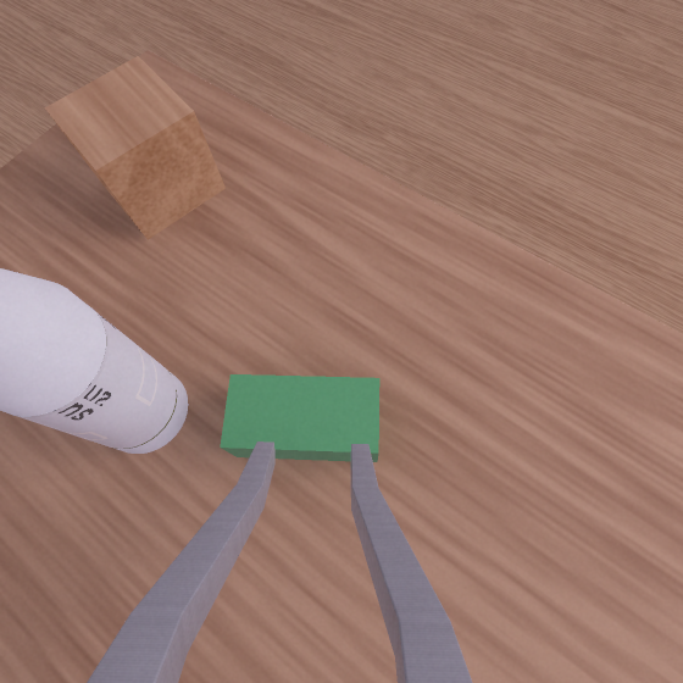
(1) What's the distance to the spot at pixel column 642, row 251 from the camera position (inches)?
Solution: 42.9 inches.
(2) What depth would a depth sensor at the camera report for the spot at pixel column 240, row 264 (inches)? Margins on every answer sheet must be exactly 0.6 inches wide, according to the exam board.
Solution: 10.5 inches.
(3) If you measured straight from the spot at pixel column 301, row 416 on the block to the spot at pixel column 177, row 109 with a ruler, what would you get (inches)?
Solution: 6.7 inches.
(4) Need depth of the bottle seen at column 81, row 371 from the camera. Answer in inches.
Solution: 5.9 inches.
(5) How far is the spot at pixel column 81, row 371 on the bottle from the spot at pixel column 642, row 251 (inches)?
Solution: 49.3 inches.
